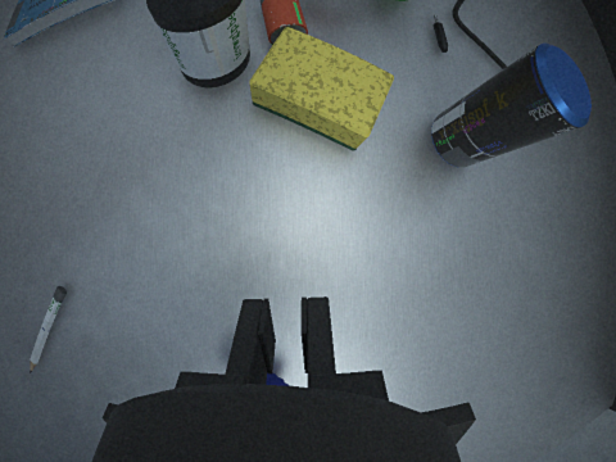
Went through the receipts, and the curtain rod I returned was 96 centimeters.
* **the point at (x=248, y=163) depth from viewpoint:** 22 centimeters.
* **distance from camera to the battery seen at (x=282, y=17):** 19 centimeters.
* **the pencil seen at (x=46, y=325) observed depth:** 19 centimeters.
